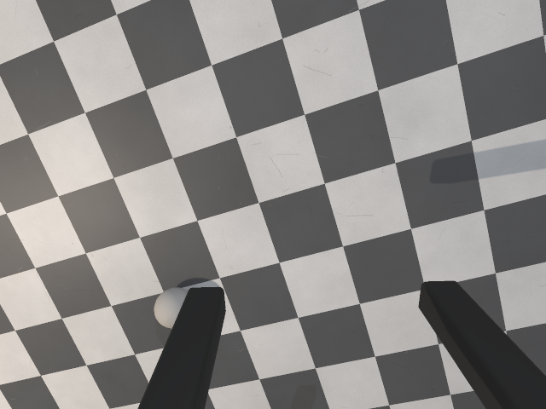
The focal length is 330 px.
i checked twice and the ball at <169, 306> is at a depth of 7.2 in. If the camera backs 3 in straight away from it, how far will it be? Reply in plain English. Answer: That would be 10.2 in.
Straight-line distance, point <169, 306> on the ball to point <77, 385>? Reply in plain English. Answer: The distance from point <169, 306> on the ball to point <77, 385> is 4.5 in.
